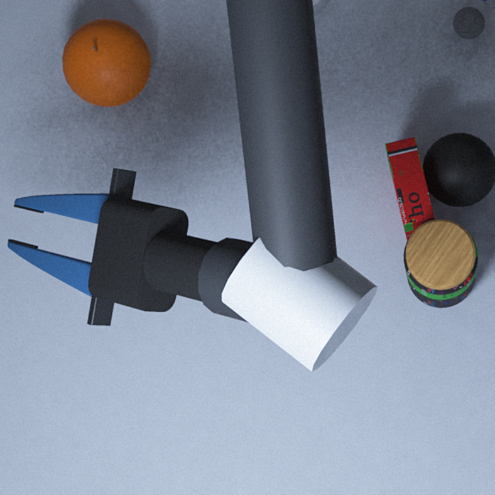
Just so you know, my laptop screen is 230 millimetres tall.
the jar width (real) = 60 millimetres.
